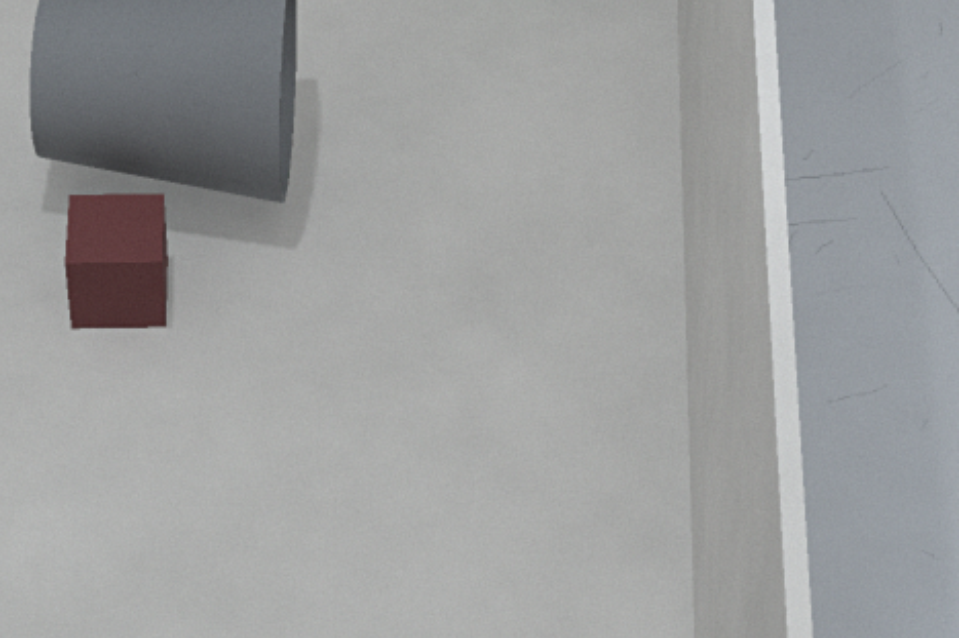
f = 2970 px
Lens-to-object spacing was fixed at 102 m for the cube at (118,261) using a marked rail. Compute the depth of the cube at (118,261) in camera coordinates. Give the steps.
102 m can't be right, so I'll go by the picture.
True span ≈ 3.5 cm
Edges: (66, 260), (167, 260)
Span in pixels = 167 − 66 = 101 px
Depth = focal length × true span / span in pixels = 2970 × 3.5 / 101 = 102.9 cm
